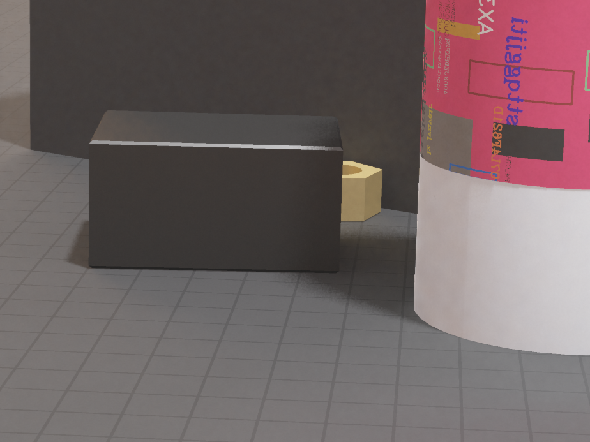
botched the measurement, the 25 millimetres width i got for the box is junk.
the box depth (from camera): 514 millimetres
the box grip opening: 67 millimetres
